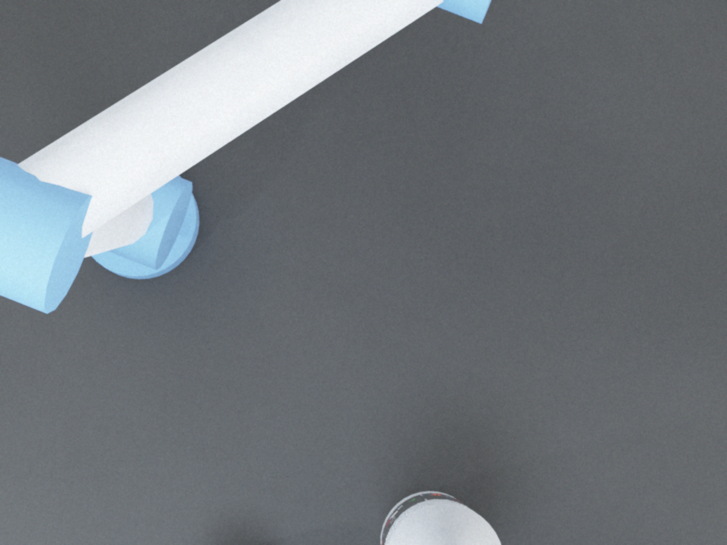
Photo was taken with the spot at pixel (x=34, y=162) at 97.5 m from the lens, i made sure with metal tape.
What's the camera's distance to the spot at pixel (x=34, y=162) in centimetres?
Roughly 97.5 cm. The 97.5 m figure must have the wrong number or unit.
